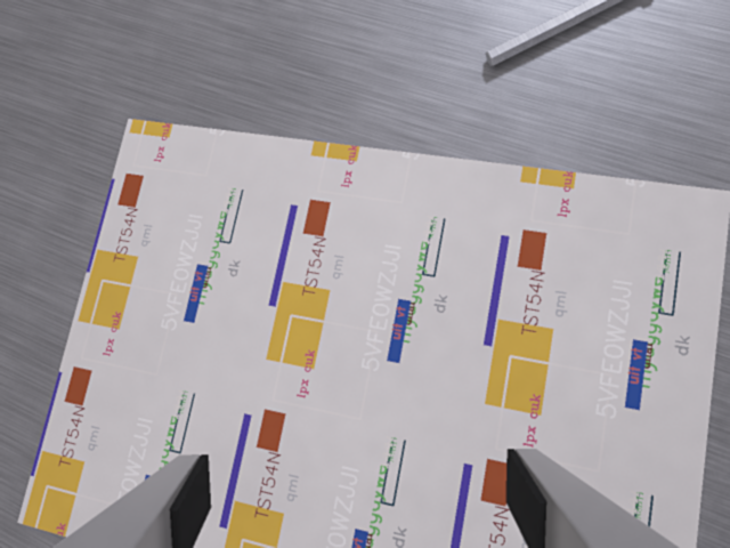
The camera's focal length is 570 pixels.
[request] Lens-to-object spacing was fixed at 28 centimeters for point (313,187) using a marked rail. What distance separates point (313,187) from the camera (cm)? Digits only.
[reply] 28
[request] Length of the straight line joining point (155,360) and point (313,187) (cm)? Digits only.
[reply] 11.3
